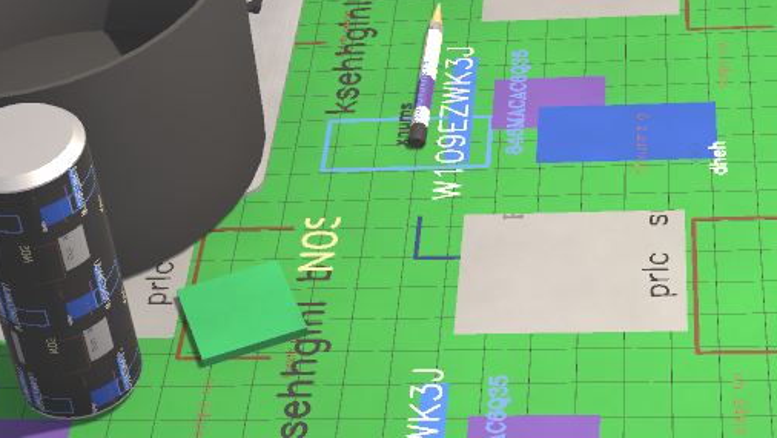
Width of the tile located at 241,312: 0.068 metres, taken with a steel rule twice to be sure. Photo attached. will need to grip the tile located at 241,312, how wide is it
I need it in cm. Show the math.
Actual span ≈ 6.8 cm (from the question)
There's nothing to calculate: the width is 6.8 cm.
